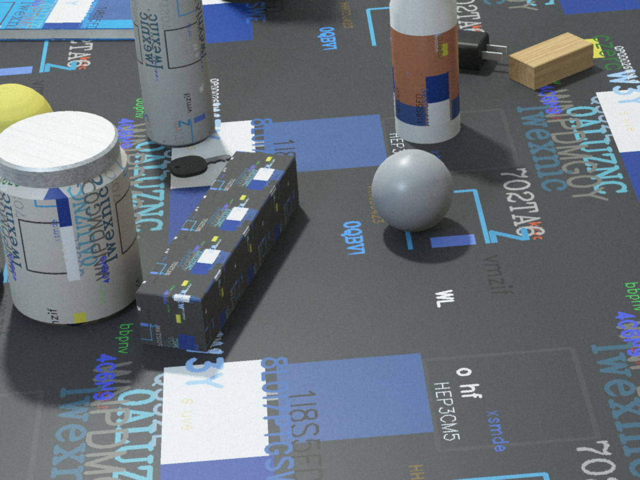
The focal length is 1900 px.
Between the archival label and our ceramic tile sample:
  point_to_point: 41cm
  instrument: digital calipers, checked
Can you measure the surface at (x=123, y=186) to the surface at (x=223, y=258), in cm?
My estimate is 7.9 cm.
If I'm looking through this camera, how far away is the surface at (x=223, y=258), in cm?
Maybe 122.3 cm.
